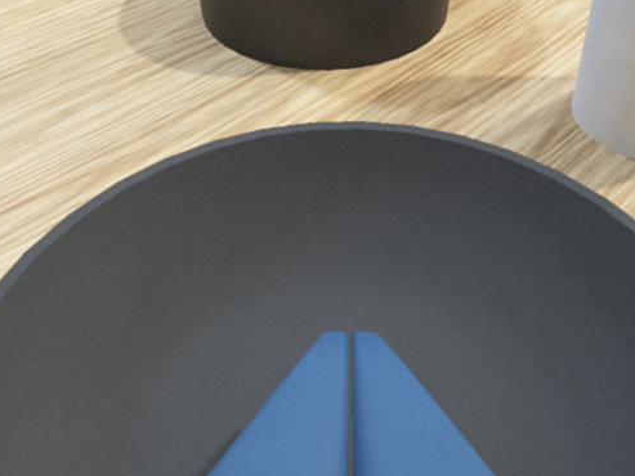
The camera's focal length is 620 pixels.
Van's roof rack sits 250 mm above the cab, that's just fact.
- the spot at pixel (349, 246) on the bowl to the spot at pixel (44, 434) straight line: 74 mm
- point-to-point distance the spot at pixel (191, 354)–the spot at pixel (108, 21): 165 mm
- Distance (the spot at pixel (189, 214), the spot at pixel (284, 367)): 40 mm
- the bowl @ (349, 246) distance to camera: 149 mm
